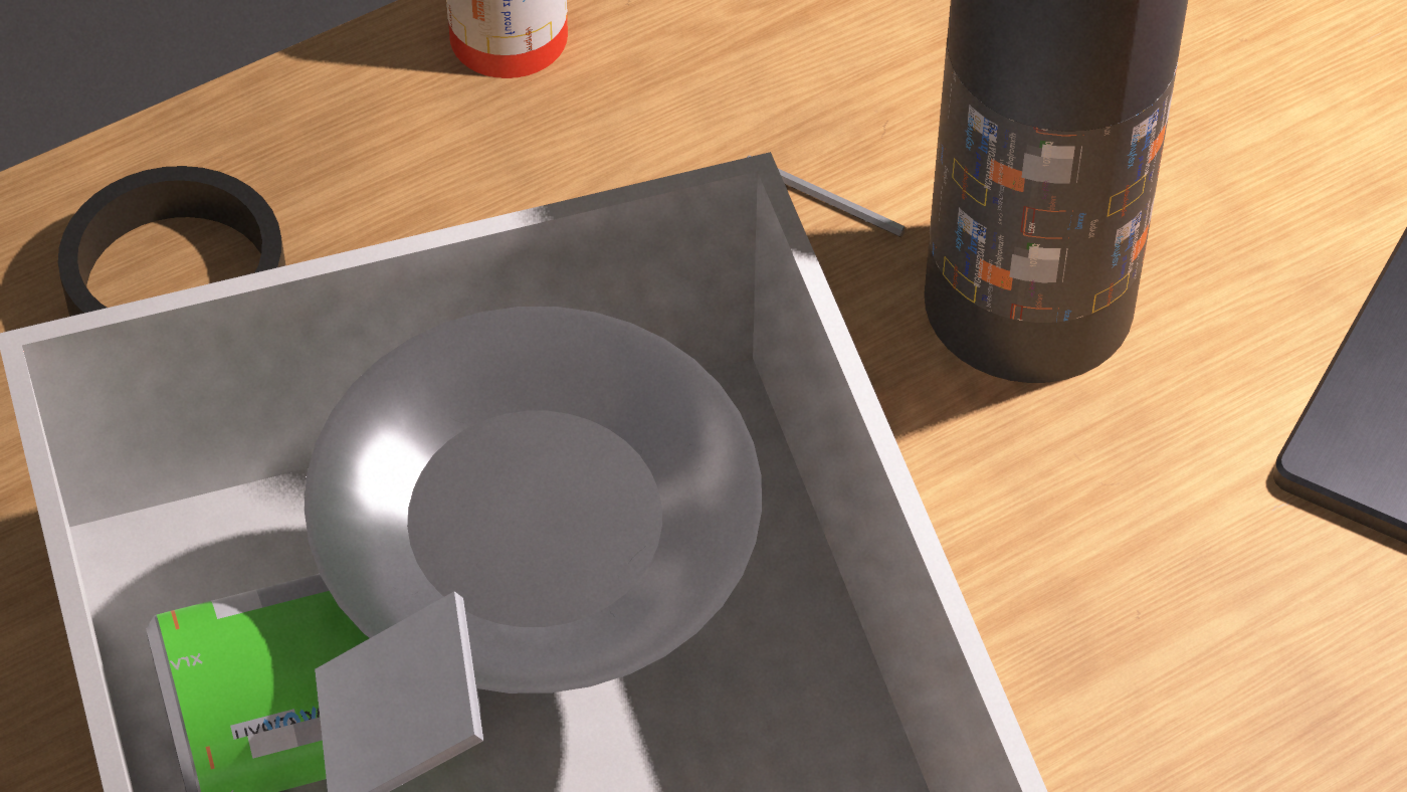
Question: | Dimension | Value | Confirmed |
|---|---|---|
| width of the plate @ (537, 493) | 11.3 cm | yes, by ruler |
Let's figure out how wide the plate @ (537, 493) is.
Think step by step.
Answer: Real size ≈ 11.3 cm (your figure)
Answer: 11.3 cm
